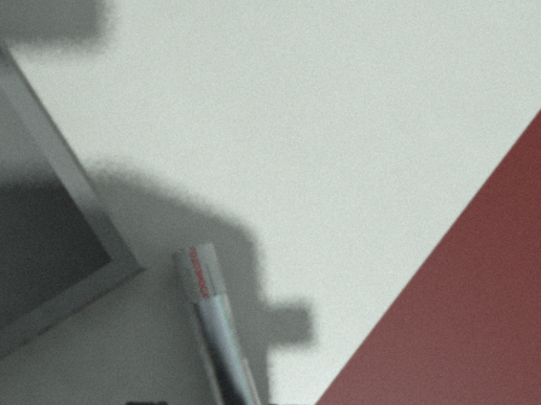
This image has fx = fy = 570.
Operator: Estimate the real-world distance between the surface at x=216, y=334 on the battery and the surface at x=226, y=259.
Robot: ~2.1 cm
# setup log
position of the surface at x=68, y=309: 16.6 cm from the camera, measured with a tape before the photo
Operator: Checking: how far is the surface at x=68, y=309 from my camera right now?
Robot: 16.6 cm
